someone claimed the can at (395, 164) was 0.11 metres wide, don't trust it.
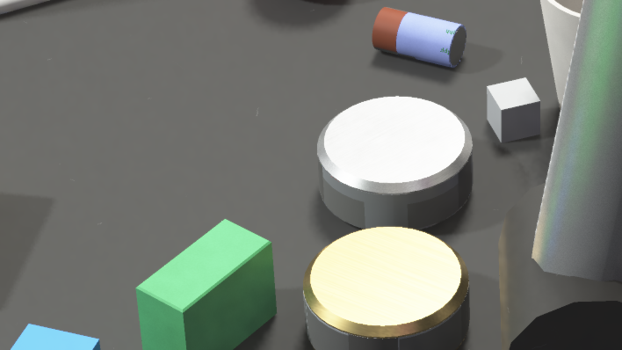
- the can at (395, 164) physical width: 0.08 metres
